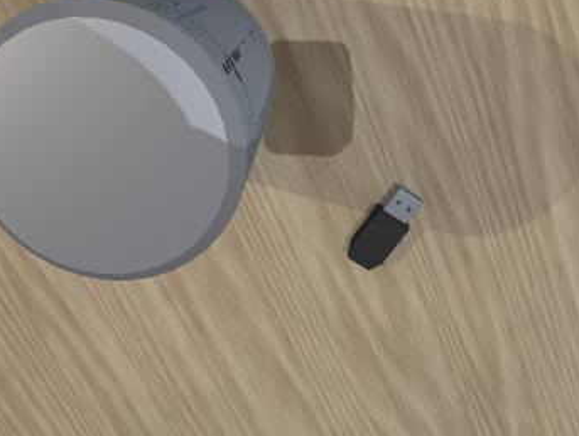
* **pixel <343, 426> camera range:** 32.7 cm
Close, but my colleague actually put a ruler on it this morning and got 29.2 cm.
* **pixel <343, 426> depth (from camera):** 29.2 cm
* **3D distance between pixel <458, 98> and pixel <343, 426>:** 15.1 cm
